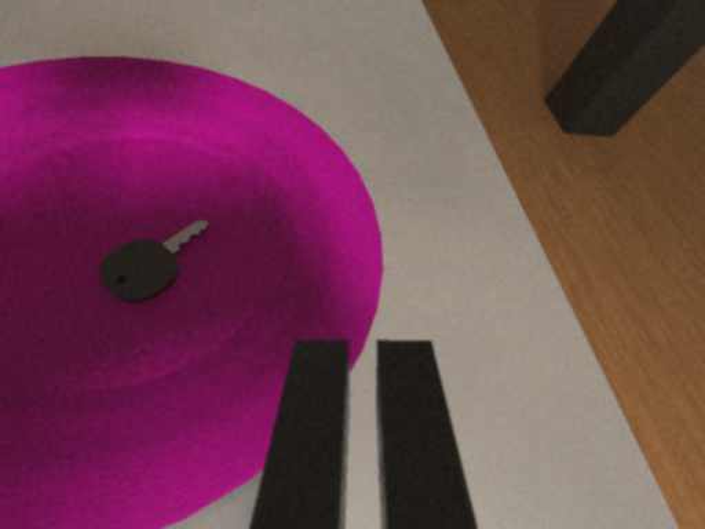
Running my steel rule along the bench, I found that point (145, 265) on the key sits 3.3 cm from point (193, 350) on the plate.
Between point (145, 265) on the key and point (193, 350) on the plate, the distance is 3.3 cm.
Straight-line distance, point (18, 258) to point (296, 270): 8.6 cm.
